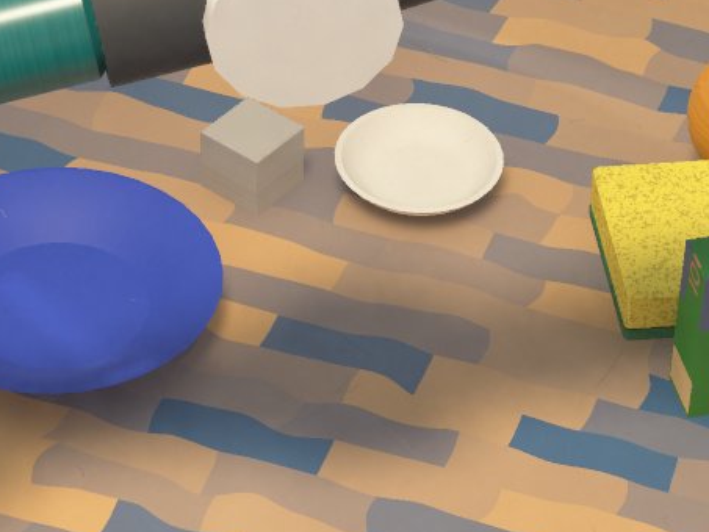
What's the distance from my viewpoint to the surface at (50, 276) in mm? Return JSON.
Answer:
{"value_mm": 1470}
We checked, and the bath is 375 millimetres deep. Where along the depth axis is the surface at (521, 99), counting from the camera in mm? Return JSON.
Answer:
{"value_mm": 1575}
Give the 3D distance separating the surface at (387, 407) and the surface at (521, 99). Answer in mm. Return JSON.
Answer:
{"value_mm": 215}
